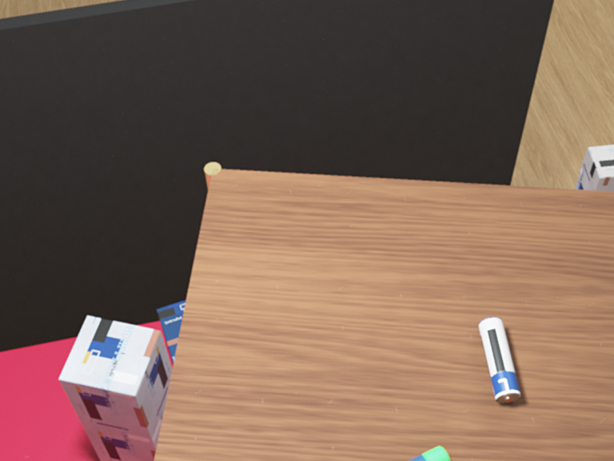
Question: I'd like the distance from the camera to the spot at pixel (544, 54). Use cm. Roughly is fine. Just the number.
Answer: 247

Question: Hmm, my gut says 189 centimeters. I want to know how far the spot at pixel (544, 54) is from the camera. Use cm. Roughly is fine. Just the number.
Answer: 247

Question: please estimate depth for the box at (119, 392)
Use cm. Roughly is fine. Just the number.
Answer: 76

